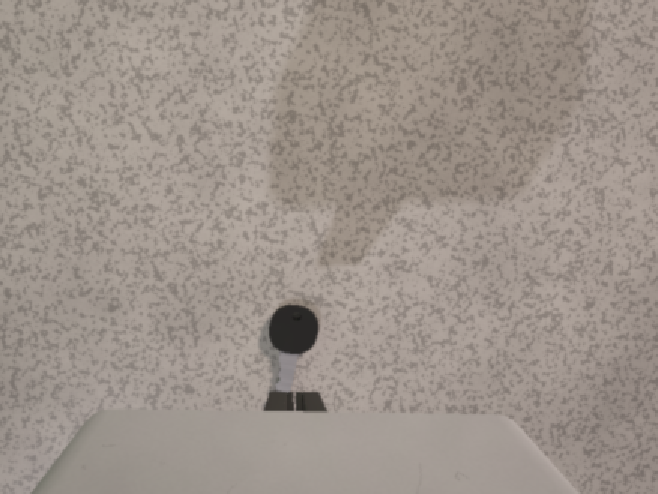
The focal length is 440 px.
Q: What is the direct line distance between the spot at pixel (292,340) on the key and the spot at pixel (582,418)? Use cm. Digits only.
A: 14.4
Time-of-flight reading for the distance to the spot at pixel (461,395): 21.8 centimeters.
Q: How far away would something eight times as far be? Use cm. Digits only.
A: 174.4
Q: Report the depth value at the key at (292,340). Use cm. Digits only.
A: 19.7
